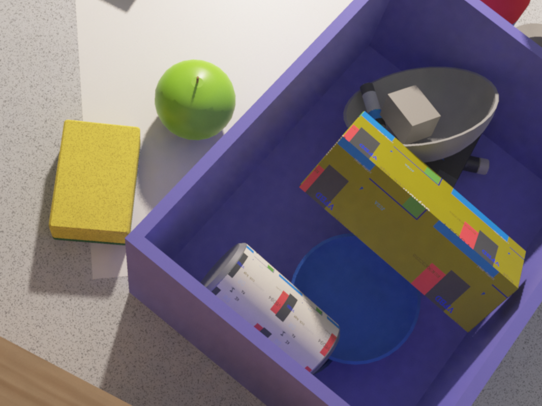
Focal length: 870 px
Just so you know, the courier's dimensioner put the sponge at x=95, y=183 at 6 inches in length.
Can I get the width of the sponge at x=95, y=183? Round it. ~4 inches
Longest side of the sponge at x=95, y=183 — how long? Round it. 6 inches
